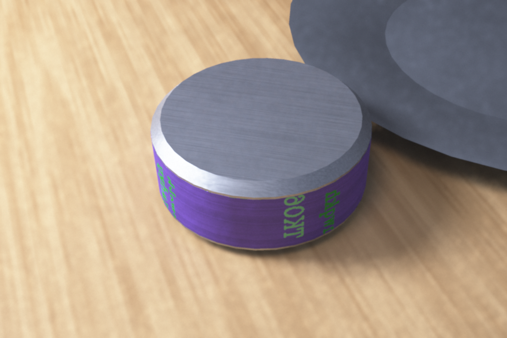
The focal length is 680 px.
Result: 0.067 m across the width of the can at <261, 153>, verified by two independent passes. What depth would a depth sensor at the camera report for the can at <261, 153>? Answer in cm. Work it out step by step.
Physical size ≈ 6.7 cm, as given
Opposite edges: (153, 154), (369, 154)
Size in pixels = 369 - 153 = 216 px
Distance = focal length · physical size / size in pixels = 680 · 6.7 / 216 = 21.1 cm
